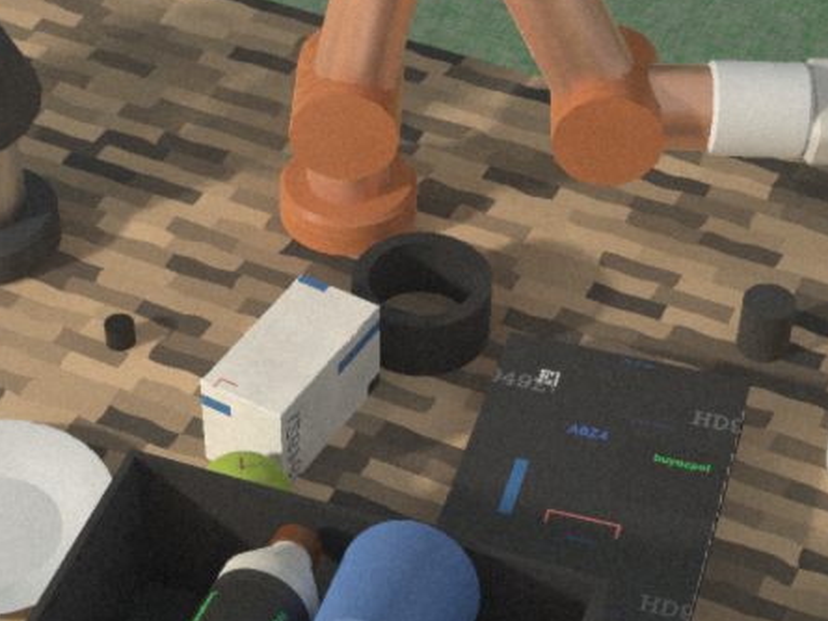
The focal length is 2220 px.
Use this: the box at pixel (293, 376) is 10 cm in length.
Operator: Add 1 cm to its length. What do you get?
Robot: 11 cm.
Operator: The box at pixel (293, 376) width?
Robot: 7 cm.
